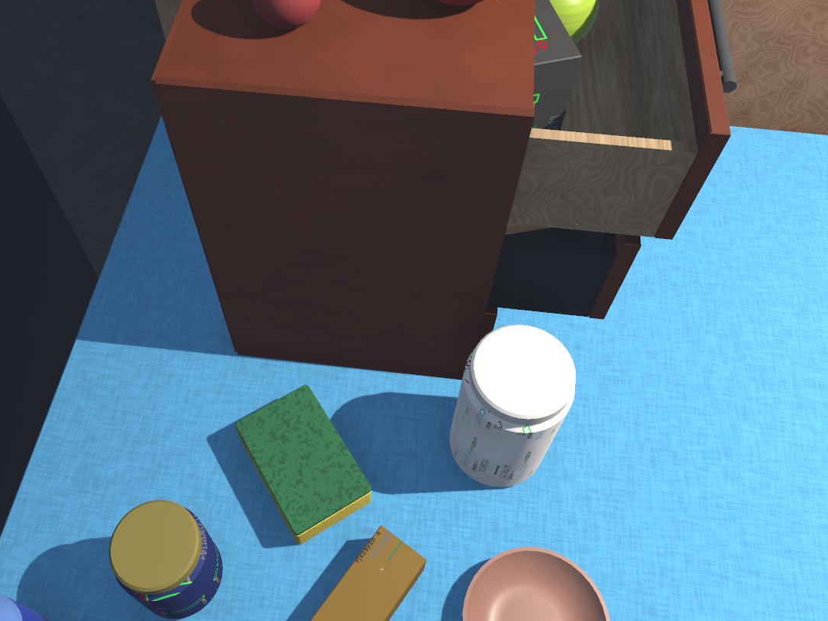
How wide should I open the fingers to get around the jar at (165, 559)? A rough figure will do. roughly 3 inches
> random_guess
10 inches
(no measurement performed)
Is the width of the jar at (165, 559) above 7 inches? no
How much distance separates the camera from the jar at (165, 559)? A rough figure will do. roughly 22 inches
